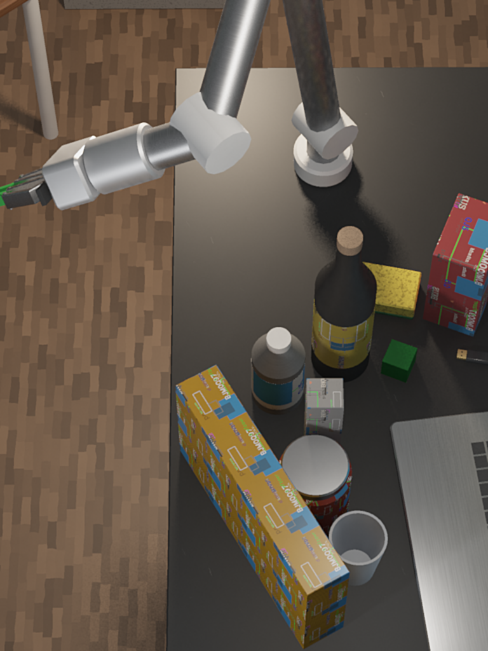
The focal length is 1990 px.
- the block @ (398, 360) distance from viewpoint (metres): 2.55
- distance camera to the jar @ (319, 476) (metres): 2.37
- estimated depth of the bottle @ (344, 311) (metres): 2.41
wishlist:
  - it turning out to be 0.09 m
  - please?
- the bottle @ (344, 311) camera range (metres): 2.41
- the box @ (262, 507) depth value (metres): 2.29
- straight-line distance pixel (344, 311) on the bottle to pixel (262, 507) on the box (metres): 0.27
